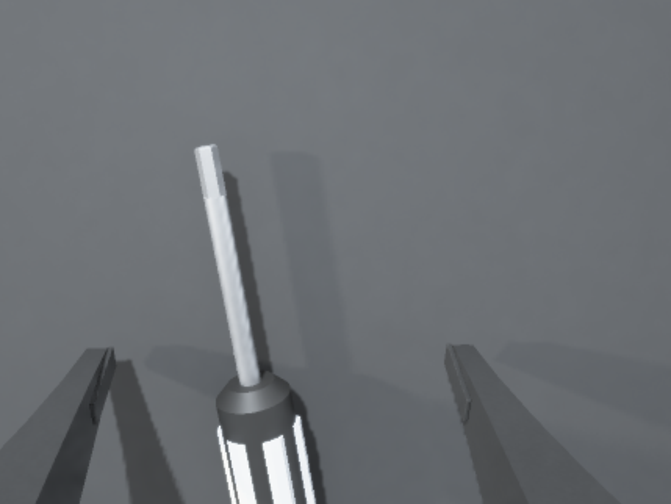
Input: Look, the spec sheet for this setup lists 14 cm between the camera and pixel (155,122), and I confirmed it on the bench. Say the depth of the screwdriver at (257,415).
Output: 14.1 cm
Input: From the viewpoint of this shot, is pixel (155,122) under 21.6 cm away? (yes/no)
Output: yes
